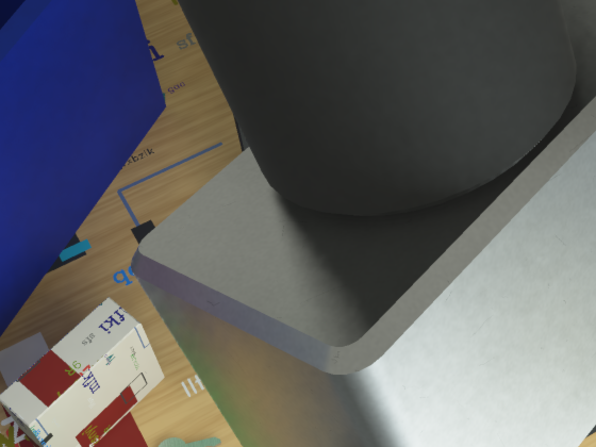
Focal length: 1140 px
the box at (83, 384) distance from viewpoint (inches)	25.4
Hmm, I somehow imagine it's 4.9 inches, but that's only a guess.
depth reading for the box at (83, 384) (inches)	25.4
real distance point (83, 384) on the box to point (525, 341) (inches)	19.7
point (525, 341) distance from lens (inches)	6.8
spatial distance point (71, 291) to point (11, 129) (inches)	5.1
